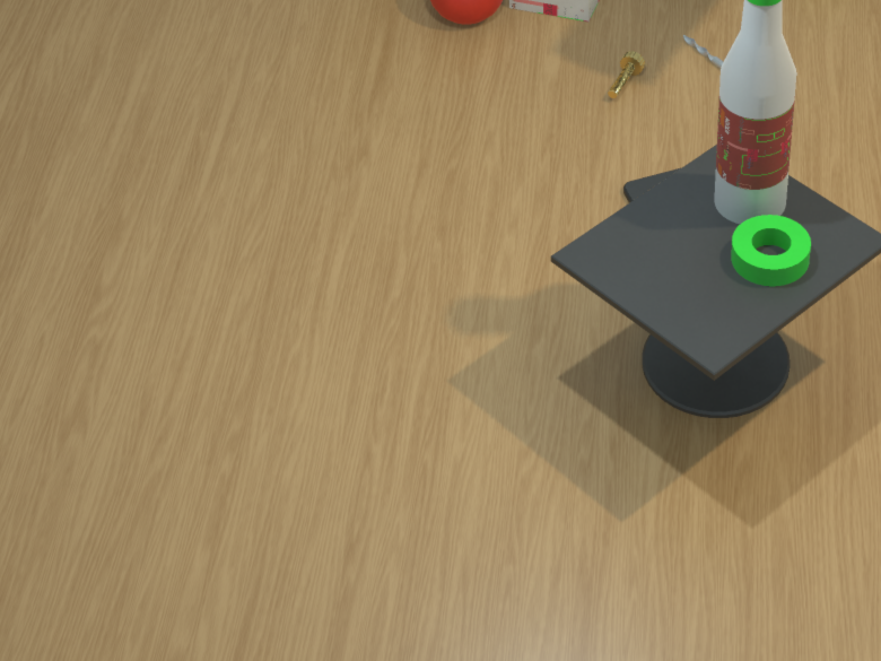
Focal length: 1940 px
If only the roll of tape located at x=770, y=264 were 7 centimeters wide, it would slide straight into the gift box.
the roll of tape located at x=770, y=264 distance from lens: 154 centimeters
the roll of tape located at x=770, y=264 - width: 6 centimeters
